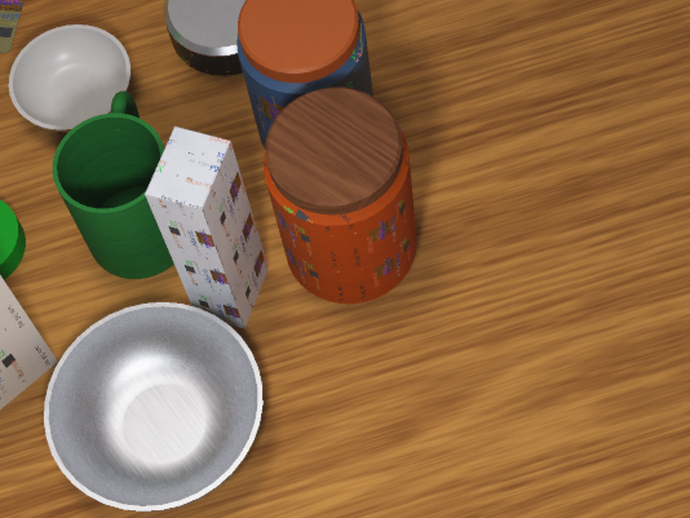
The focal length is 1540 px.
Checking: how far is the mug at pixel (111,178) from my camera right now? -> Around 104.2cm.
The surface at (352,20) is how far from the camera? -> Around 95.6cm.
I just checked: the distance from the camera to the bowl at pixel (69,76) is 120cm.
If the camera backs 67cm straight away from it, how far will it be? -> 187cm.
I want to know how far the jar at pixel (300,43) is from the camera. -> Around 103.3cm.
